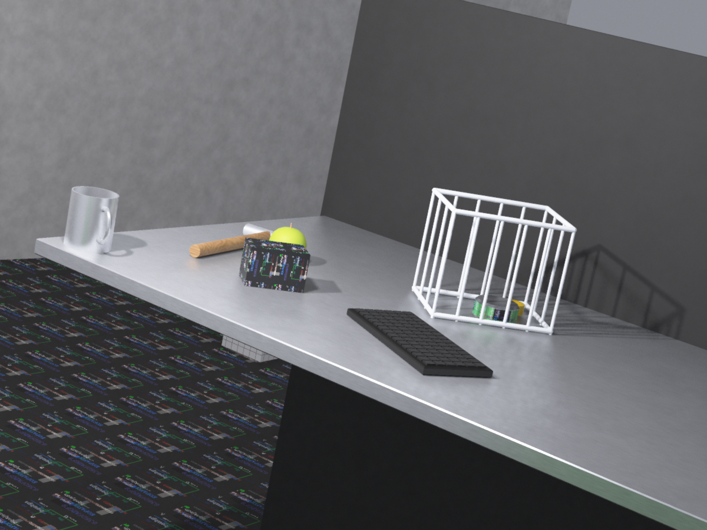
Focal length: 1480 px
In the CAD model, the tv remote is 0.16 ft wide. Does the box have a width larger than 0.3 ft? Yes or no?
yes
